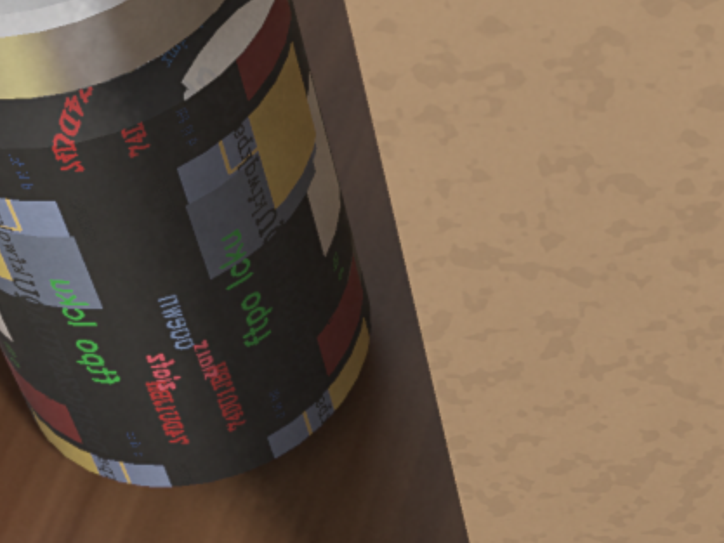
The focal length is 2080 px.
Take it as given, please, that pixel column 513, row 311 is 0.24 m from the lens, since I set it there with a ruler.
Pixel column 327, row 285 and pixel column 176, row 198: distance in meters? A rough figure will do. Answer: 0.05 m
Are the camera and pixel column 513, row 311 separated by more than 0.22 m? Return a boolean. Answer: True
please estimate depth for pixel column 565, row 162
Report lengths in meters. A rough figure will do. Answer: 0.22 m
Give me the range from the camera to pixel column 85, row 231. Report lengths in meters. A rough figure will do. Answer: 0.34 m
